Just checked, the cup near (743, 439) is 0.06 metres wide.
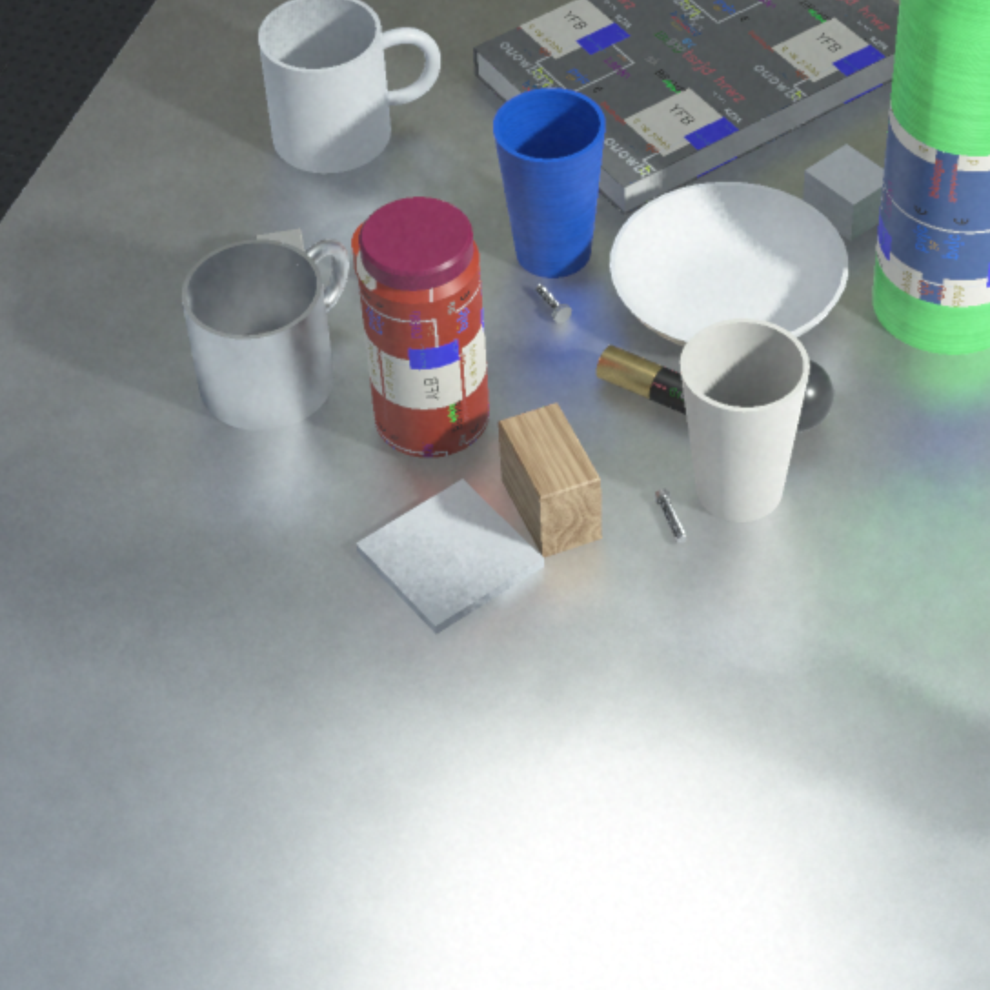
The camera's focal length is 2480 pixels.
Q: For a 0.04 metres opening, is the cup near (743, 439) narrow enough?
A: no
